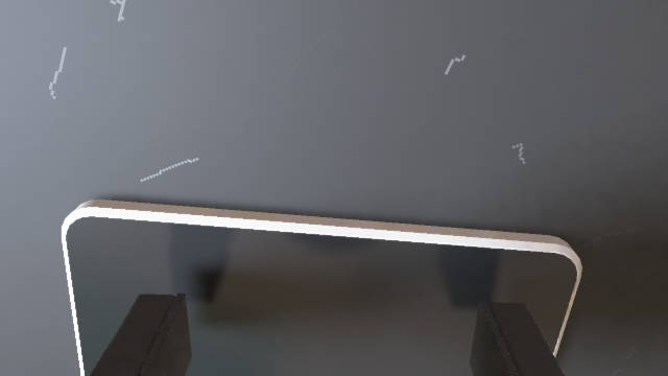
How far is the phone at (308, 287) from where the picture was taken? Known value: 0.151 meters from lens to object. Based on your figure, 0.151 meters.
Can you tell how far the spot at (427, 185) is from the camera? 0.147 meters from the camera.
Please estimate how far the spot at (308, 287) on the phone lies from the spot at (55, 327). I get 0.085 meters.
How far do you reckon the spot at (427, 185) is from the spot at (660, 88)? I get 0.064 meters.
